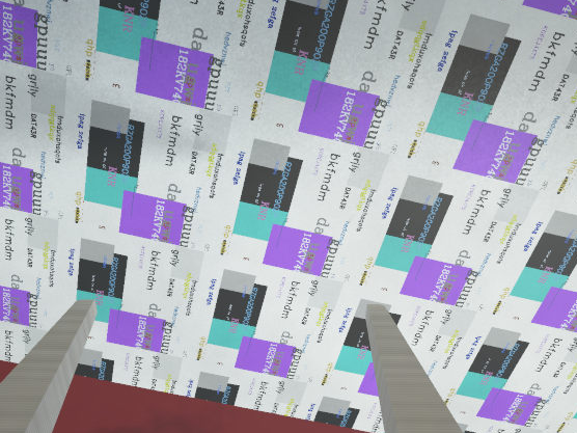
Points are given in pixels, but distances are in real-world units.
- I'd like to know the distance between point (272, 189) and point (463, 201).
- 7 cm
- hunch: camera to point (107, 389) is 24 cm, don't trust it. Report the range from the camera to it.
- 25 cm
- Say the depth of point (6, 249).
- 21 cm
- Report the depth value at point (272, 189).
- 20 cm
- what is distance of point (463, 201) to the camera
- 20 cm
